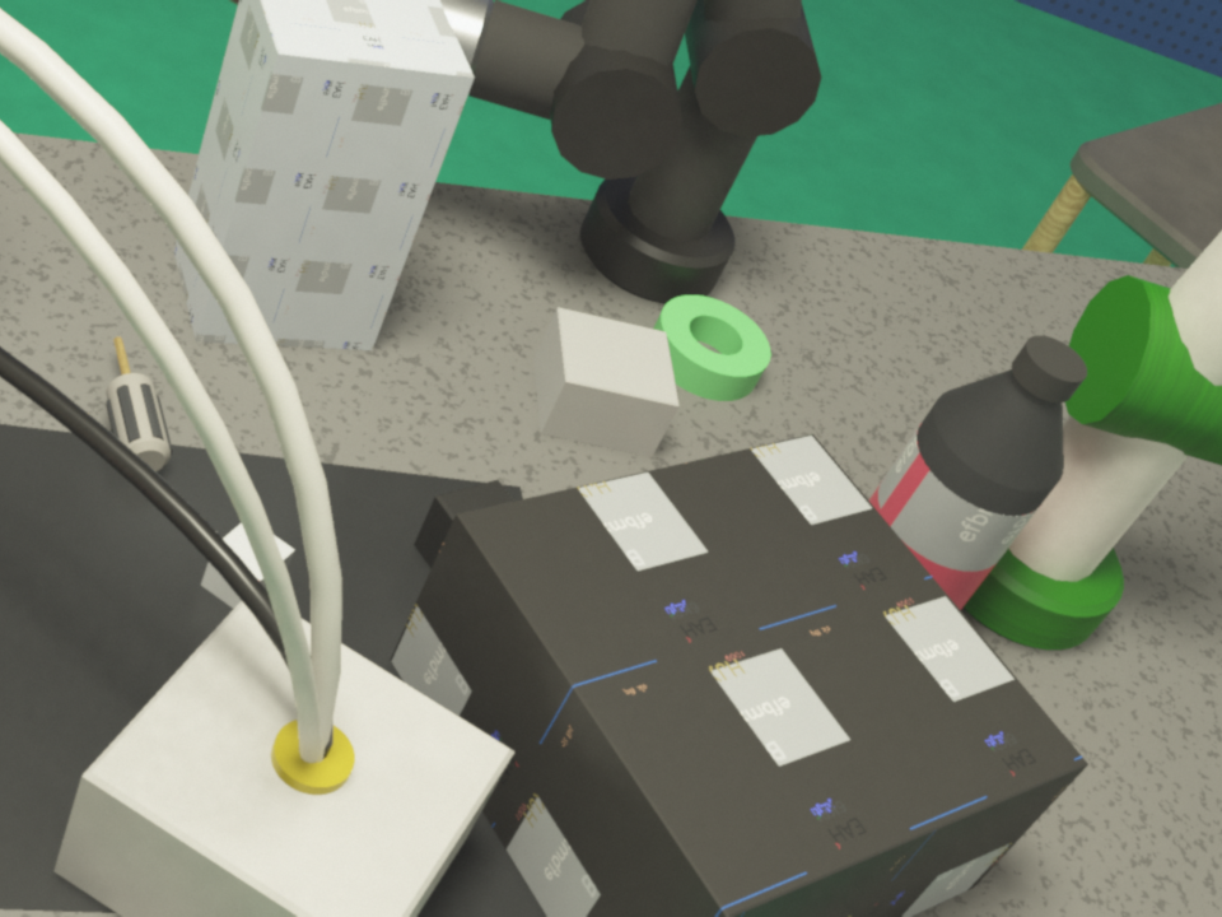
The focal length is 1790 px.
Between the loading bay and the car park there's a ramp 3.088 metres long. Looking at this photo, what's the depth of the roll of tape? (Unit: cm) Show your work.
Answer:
True span ≈ 6.2 cm
Edges: (657, 322), (760, 373)
Span in pixels = sqrt((760 - 657)^2 + (373 - 322)^2) = 115 px
Distance = focal length * true span / span in pixels = 1790 * 6.2 / 115 = 96.5 cm
